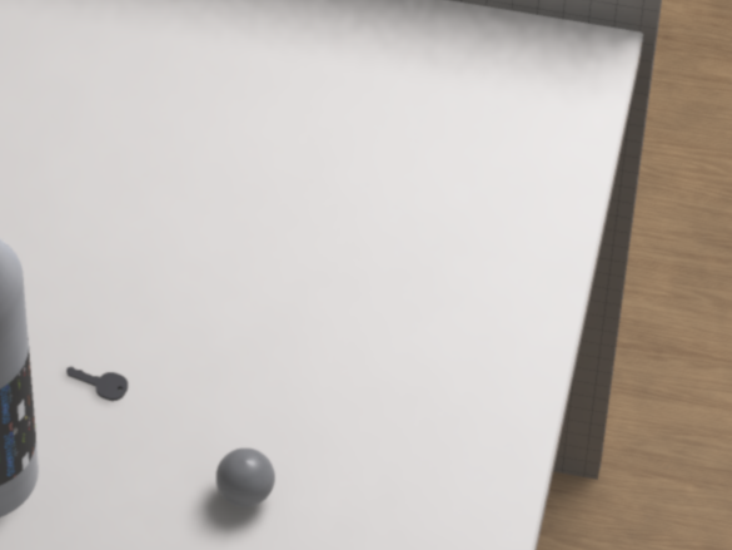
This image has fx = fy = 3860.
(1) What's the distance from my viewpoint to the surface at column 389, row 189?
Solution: 2.95 m
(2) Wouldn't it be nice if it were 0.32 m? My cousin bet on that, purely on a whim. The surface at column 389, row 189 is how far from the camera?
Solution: 2.95 m
